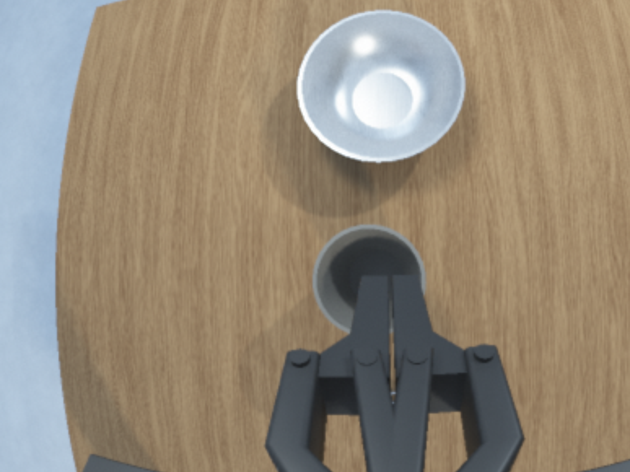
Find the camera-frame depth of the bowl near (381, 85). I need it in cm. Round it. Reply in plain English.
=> The bowl near (381, 85) has a depth from the camera of 40 centimeters.
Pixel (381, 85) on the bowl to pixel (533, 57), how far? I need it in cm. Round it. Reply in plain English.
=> Taking depth into account, pixel (381, 85) on the bowl and pixel (533, 57) are 17 centimeters apart.
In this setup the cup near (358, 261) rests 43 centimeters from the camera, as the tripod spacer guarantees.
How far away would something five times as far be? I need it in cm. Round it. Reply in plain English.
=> That comes to 215 centimeters.
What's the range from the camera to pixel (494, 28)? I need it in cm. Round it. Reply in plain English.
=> Pixel (494, 28) sits 42 centimeters from the camera.
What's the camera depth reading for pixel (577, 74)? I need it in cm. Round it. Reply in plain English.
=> The camera sees pixel (577, 74) at a depth of 40 centimeters.
